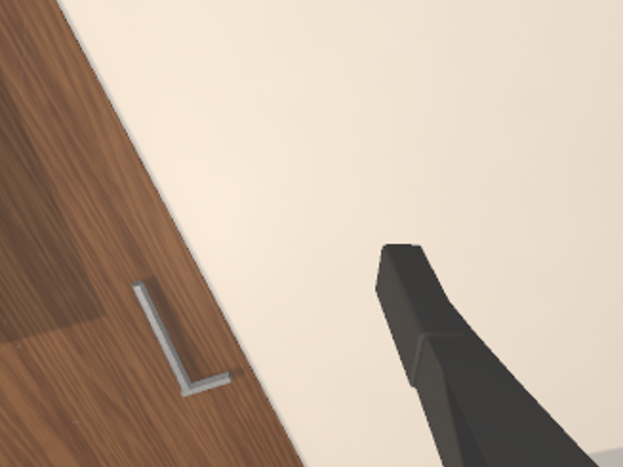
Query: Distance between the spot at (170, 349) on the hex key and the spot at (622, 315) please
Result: 18.8 cm
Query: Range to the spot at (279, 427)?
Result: 30.5 cm
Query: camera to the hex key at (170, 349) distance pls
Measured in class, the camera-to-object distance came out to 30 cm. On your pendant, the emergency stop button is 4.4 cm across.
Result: 30 cm
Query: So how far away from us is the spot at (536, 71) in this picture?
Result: 27.1 cm
